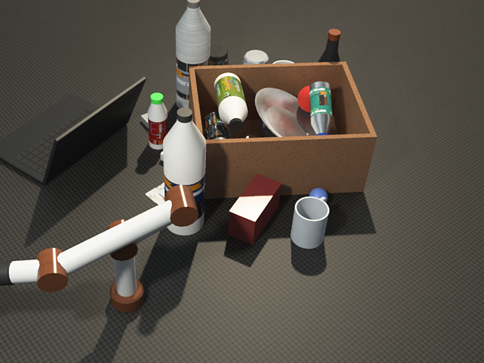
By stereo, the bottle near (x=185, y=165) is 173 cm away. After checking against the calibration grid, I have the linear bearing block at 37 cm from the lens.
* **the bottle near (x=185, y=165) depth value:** 173 cm
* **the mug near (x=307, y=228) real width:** 9 cm
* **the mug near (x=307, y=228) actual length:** 14 cm
